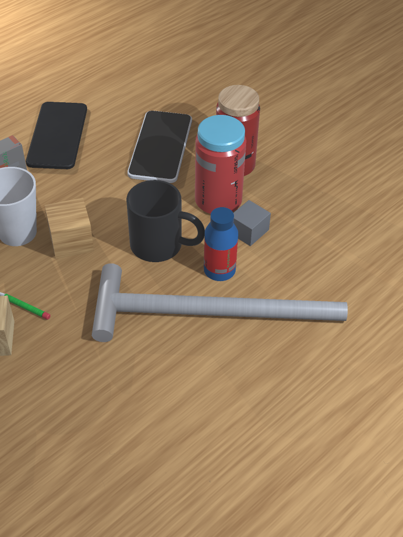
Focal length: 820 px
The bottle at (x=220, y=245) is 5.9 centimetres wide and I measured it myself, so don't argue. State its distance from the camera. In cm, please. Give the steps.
Physical span = 5.9 cm (as stated)
Edges: (204, 243), (237, 245)
Span in pixels = sqrt((237 - 204)^2 + (245 - 243)^2) = 33 px
Depth = focal length * physical span / span in pixels = 820 * 5.9 / 33 = 146.6 cm
